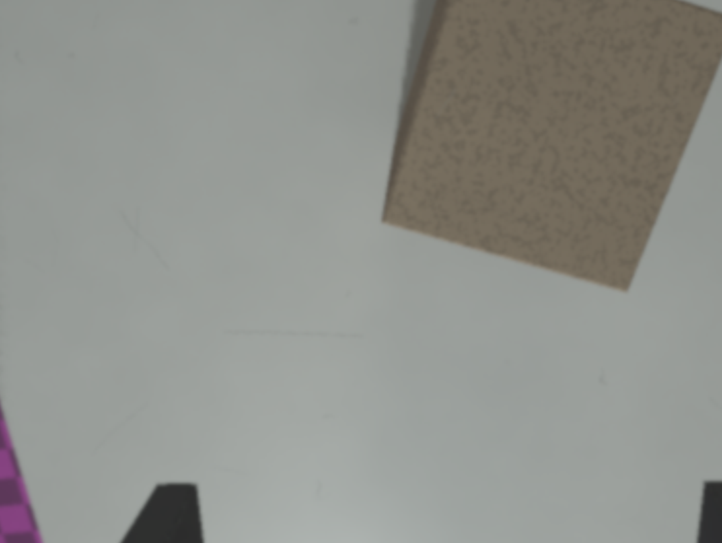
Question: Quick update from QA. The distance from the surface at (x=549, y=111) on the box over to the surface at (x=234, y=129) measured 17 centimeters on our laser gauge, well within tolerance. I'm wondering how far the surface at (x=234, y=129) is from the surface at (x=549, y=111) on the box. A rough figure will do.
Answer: That's given as 17 centimeters.

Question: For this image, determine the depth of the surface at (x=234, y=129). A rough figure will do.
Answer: The depth is 32 centimeters.

